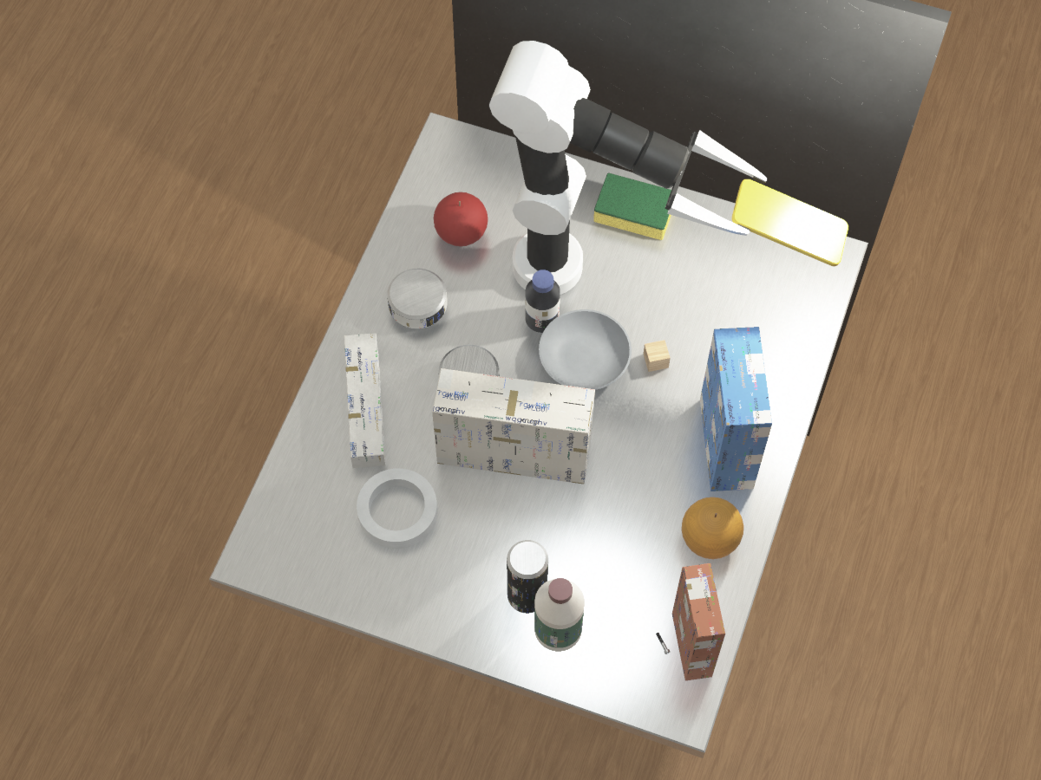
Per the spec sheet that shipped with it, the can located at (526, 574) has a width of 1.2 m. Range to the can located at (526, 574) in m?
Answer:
2.22 m.
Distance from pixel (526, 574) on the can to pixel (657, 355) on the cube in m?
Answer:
0.43 m.
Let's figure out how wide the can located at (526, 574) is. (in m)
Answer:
1.2 m can't be right. It looks like about 0.05 m.
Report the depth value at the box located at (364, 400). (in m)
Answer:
2.44 m.
